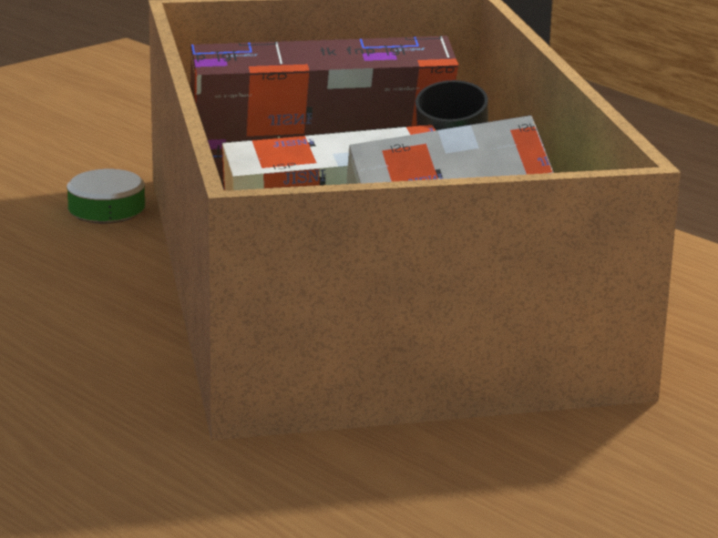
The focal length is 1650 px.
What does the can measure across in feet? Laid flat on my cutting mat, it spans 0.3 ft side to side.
0.3 ft
